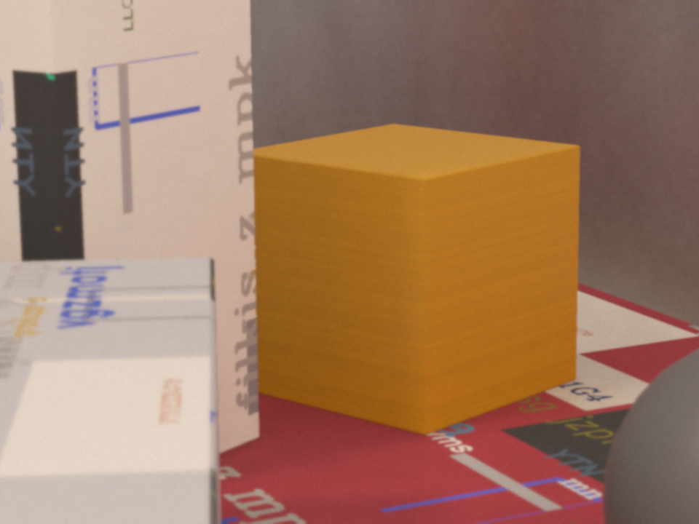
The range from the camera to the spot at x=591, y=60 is 0.69 m.
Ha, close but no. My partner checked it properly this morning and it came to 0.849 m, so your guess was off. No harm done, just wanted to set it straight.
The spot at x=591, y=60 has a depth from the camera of 0.849 m.
